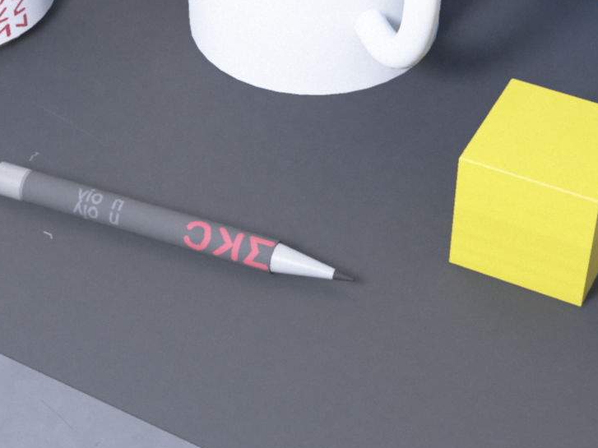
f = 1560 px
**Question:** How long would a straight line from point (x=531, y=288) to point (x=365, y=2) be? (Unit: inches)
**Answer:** 4.1 inches.

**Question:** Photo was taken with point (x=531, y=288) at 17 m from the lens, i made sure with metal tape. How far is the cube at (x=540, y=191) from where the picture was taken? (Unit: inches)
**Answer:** 15.8 inches.

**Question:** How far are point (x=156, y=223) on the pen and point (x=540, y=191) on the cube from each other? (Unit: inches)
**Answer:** 4.2 inches.

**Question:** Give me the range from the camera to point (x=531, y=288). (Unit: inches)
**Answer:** I think there's been a mix-up: it looks like 16.7 inches, not 17 m.

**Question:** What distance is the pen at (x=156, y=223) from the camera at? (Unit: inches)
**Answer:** 17.1 inches.

